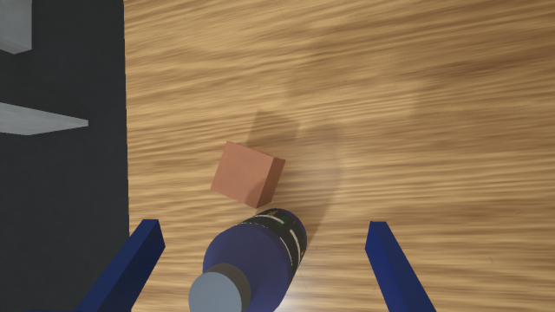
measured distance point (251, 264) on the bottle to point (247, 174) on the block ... 8.3cm.
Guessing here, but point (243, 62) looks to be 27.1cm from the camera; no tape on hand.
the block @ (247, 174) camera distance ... 21.2cm.
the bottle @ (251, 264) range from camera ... 14.5cm.
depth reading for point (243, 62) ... 27cm.
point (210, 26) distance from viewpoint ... 28.3cm.
